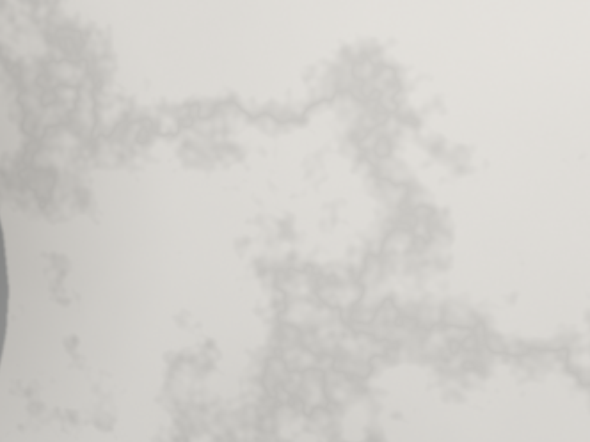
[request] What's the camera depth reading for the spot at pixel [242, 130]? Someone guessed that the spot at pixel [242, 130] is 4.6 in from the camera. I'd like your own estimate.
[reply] around 6.4 in
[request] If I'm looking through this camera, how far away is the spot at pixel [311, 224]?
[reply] around 6.4 in
